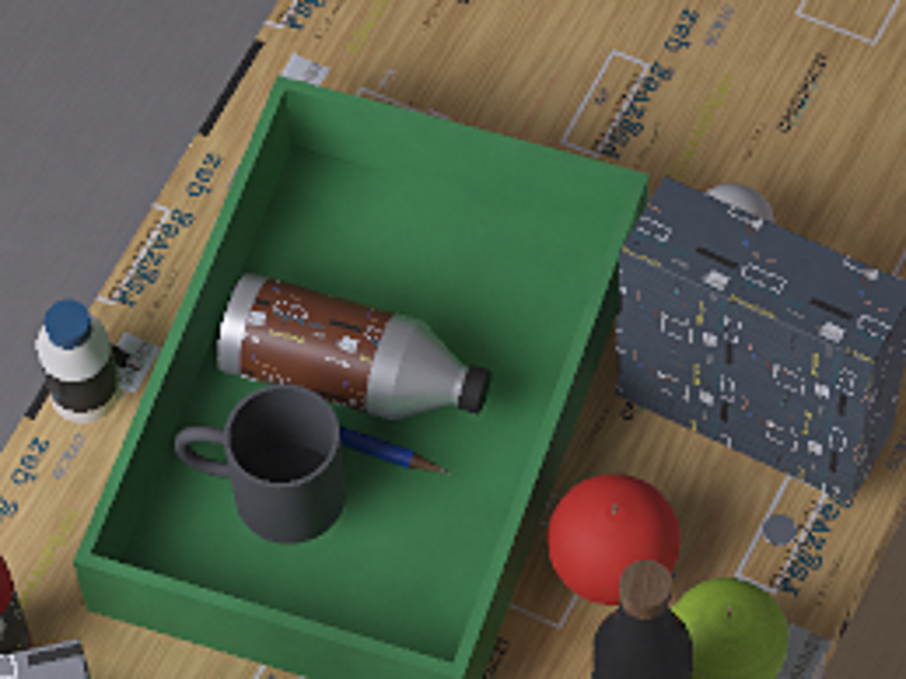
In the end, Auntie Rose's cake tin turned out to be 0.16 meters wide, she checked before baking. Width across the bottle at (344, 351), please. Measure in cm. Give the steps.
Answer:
Distance from the camera ≈ 238.4 cm
Edges: (341, 405), (370, 304)
Apparent span = sqrt((370 - 341)^2 + (405 - 304)^2) = 105 px
Focal length ≈ 3660 px
Real span = distance from the camera * apparent span / focal length = 238.4 * 105 / 3660 = 6.8 cm
